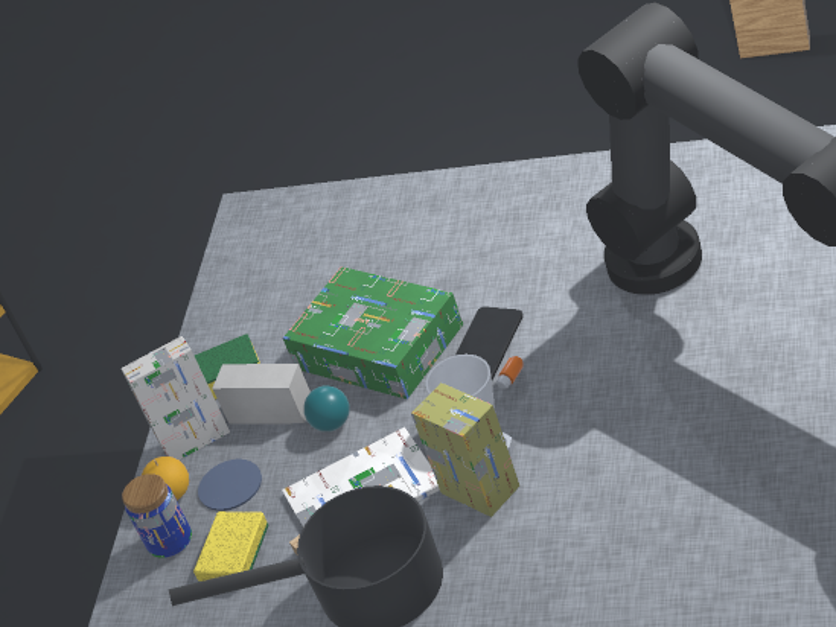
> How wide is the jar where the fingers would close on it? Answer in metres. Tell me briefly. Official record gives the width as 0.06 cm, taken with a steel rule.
0.06 cm can't be right. It looks like about 0.06 m.
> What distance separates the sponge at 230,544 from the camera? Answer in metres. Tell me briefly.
2.69 m from the camera.
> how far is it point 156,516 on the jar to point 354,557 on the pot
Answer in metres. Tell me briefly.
Close to 0.27 m.
